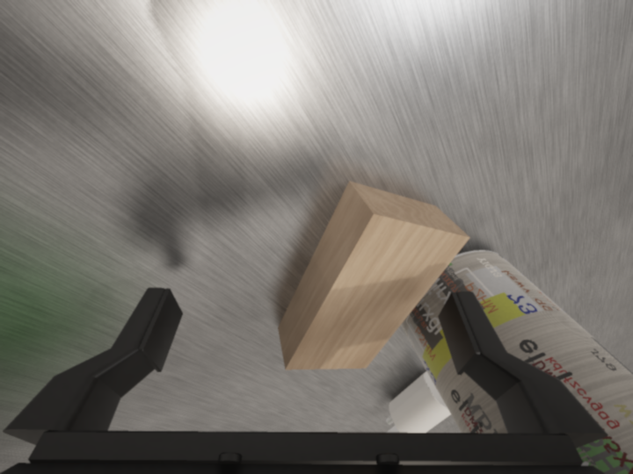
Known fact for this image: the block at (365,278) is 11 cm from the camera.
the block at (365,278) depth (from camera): 11 cm.
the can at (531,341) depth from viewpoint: 10.9 cm.
